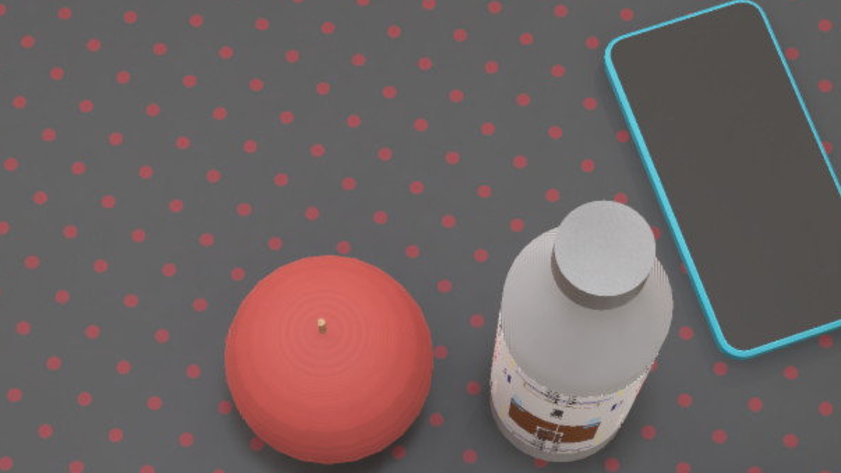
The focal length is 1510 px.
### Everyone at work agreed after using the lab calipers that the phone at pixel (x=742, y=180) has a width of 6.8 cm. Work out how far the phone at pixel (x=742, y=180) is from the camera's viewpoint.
Approx. 58.2 cm.

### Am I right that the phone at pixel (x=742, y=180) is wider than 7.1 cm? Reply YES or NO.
NO.

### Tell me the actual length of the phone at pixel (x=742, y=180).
Approx. 13.9 cm.

